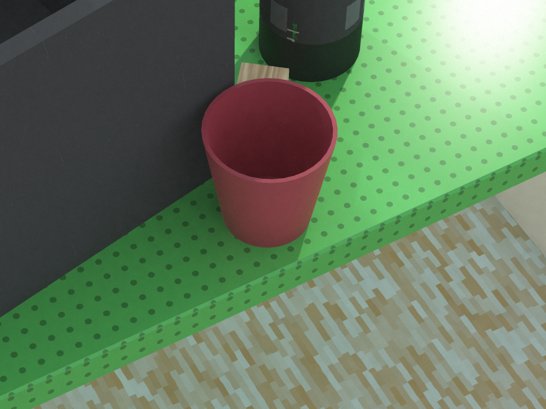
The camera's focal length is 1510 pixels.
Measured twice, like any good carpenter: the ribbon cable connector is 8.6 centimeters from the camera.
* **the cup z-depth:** 103.4 centimeters.
